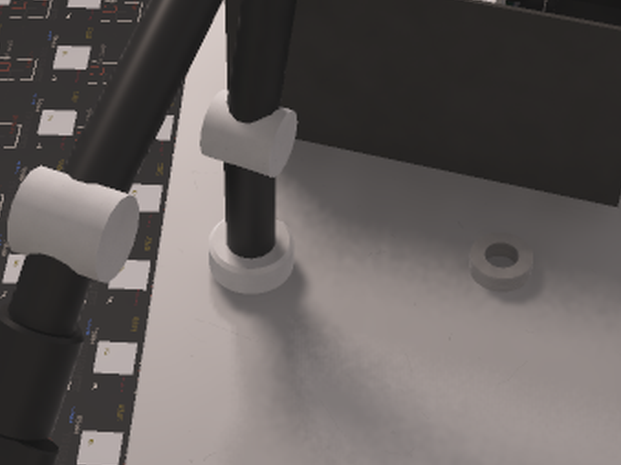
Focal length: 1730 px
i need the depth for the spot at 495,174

1.72 m.

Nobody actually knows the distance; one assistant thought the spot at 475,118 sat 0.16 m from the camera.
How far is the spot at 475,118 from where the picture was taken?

1.67 m.

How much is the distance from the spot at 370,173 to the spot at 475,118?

0.13 m.

